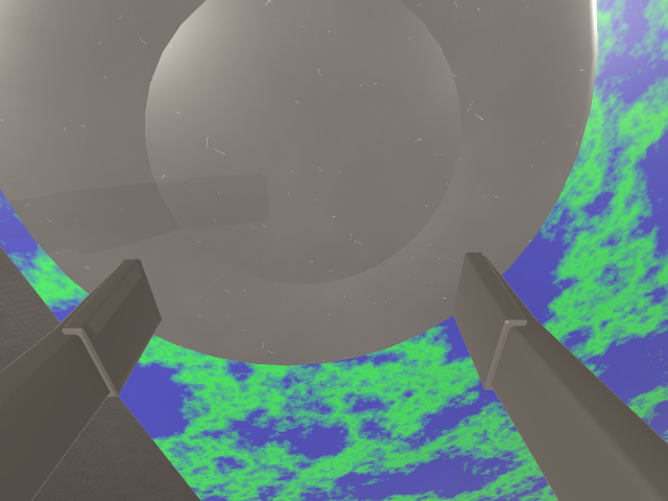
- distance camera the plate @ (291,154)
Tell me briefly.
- It's roughly 16.8 centimetres from the lens.
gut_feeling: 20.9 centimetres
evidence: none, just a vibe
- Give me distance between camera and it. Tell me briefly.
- Close to 16.8 centimetres.
